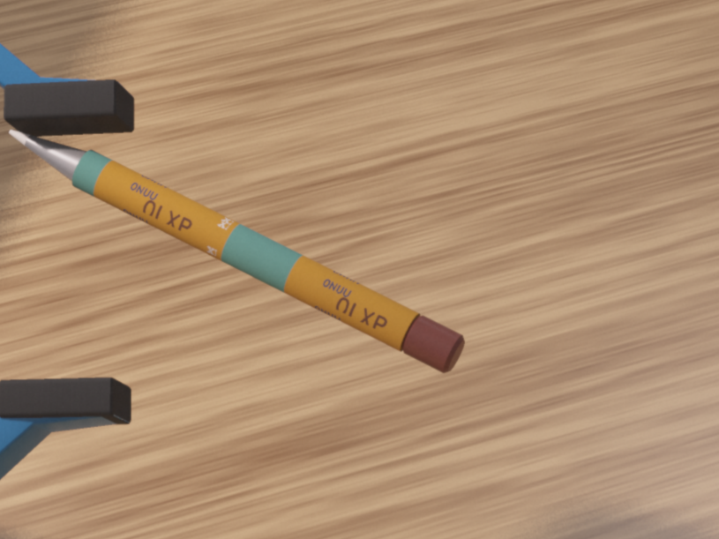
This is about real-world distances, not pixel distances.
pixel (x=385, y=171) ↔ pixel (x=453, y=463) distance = 15.2 cm.
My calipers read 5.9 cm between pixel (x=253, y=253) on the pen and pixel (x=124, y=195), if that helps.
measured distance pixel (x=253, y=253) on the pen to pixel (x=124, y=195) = 5.9 cm.
